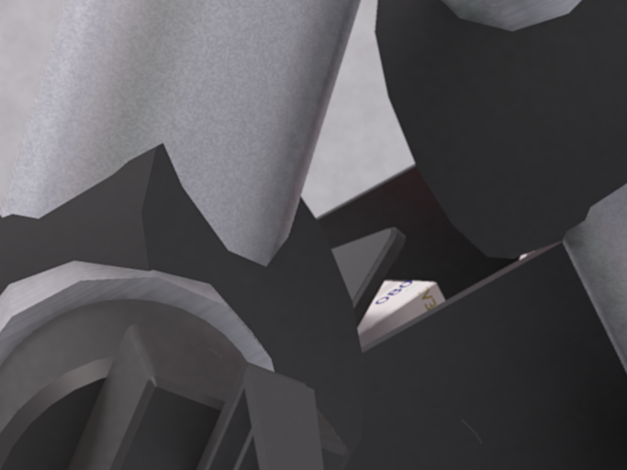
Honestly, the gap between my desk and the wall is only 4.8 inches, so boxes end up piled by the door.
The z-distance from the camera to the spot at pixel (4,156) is 140.5 inches.
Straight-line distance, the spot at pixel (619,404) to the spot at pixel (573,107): 7.8 inches.
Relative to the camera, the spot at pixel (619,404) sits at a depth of 23.9 inches.
